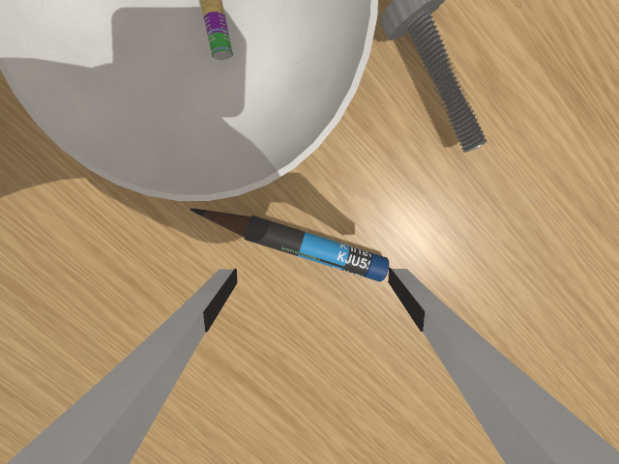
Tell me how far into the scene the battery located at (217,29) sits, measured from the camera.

Roughly 136 mm.

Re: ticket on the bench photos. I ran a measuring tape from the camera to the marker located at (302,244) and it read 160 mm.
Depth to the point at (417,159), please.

Roughly 163 mm.

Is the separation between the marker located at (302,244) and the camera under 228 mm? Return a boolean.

True

